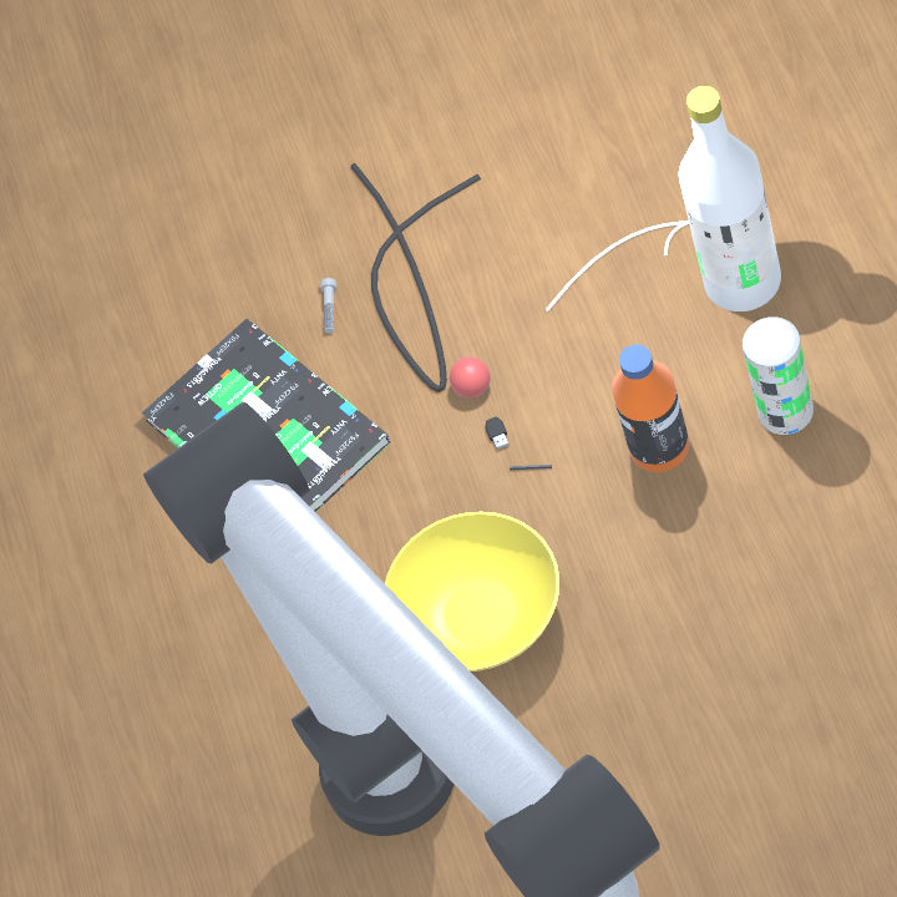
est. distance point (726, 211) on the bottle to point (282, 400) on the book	0.49 meters
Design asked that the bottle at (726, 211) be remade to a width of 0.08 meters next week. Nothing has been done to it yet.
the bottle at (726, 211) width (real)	0.07 meters
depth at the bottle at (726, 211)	3.39 meters
